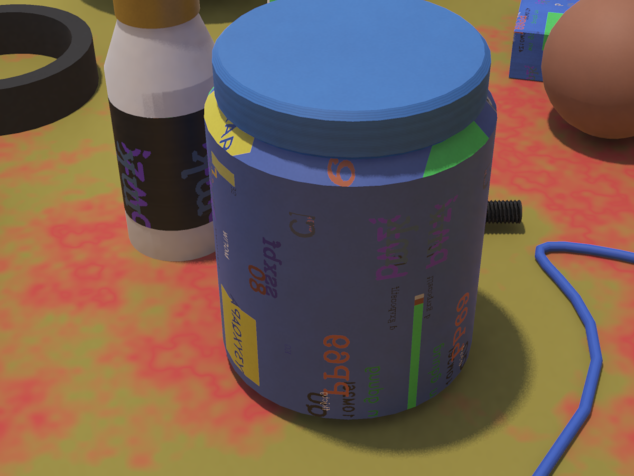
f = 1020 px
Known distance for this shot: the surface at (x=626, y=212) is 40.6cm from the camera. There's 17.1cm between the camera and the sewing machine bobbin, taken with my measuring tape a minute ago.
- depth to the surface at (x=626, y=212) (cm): 40.6
